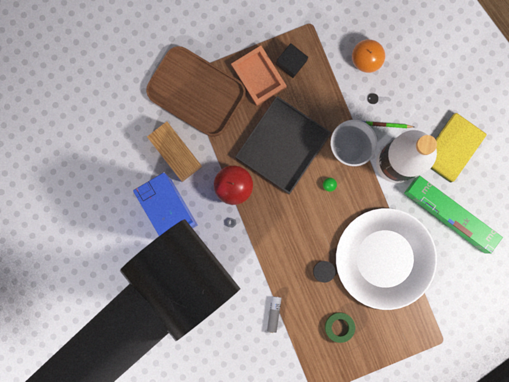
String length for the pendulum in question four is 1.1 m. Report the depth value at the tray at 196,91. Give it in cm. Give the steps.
True span ~ 16.9 cm
Opposite edges: (157, 68), (234, 114)
Span in pixels = sqrt((234 - 157)**2 + (114 - 68)**2) = 90 px
Focal length ~ 940 px
Distance from the camera = focal length * true span / span in pixels = 940 * 16.9 / 90 = 176.5 cm
